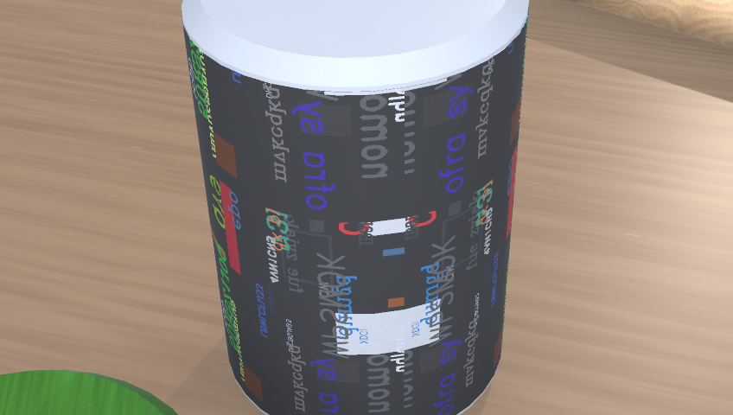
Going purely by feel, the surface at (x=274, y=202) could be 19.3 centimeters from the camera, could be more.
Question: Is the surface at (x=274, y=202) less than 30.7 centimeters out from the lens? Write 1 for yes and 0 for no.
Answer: 1

